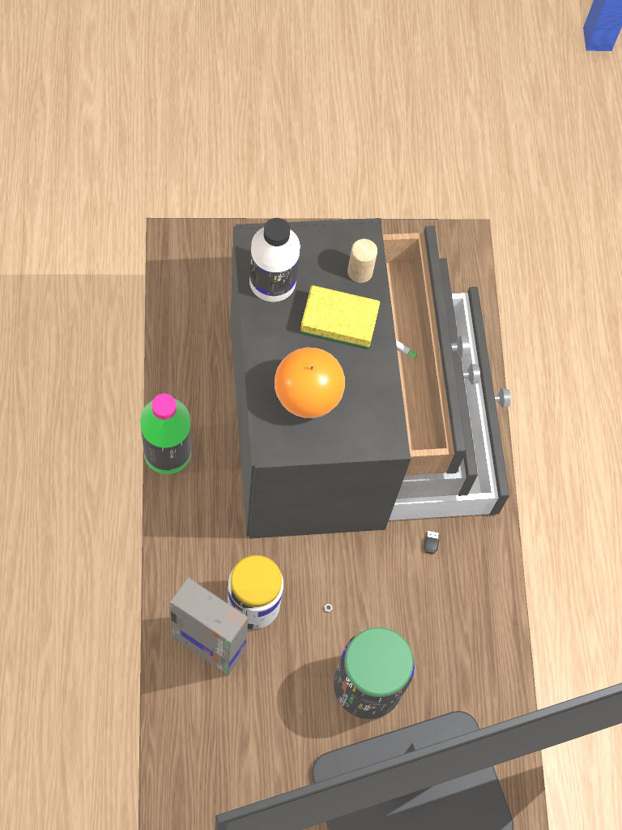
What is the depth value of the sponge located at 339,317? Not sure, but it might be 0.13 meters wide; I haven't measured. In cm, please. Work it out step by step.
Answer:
Actual span ≈ 8.4 cm
Edges: (305, 309), (374, 325)
Span in the image = √((374 − 305)² + (325 − 309)²) = 71 px
Focal length ≈ 1400 px
Distance from the camera = focal length × actual span ÷ span in the image = 1400 × 8.4 ÷ 71 = 165.6 cm
